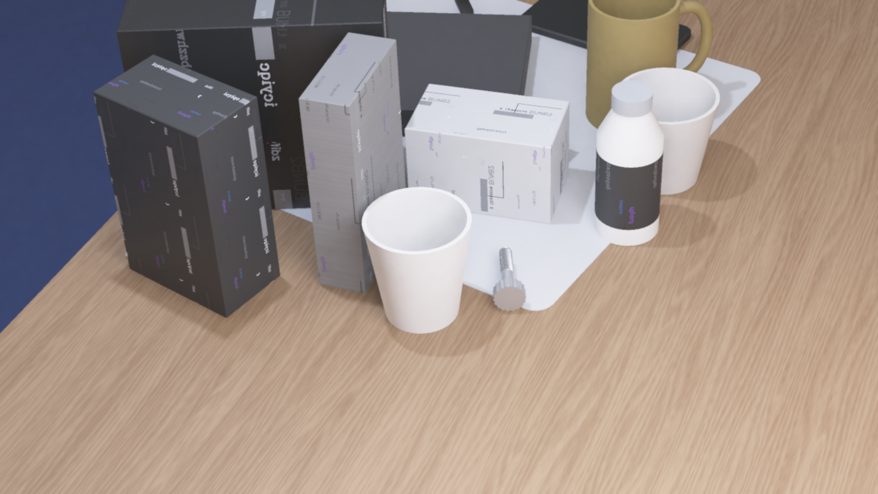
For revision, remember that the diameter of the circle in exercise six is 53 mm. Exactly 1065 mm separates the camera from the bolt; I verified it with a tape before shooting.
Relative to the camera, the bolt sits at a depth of 1065 mm.
